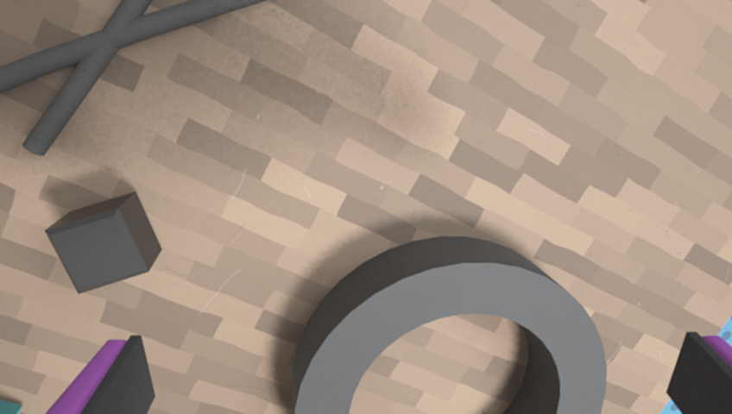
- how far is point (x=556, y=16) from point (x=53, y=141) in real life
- 15.9 centimeters
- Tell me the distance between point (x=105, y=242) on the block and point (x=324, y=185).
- 6.7 centimeters
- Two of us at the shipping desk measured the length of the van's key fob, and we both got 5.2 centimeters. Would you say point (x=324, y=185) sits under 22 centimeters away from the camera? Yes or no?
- yes
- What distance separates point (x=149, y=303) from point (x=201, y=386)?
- 3.7 centimeters
